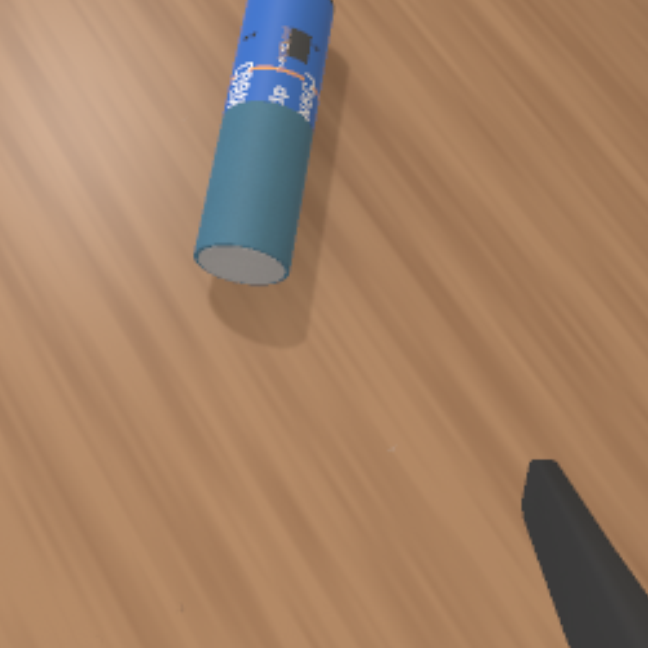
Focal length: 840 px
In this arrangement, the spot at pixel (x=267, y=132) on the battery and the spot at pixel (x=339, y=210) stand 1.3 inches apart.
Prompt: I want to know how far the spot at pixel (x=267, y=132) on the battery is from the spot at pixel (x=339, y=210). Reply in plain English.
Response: It comes to 1.3 inches.

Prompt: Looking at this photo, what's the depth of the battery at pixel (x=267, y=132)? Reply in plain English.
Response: Depth: 8.3 inches.

